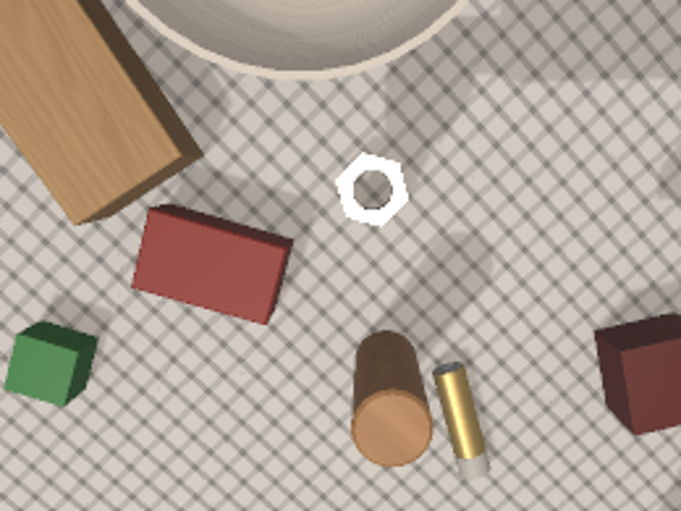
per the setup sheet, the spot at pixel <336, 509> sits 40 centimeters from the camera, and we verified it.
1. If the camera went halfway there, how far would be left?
Going by the figure you gave, it's 20 centimeters.
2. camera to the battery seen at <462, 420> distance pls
Seen from the camera, the battery seen at <462, 420> lies at a depth of 37.3 centimeters.
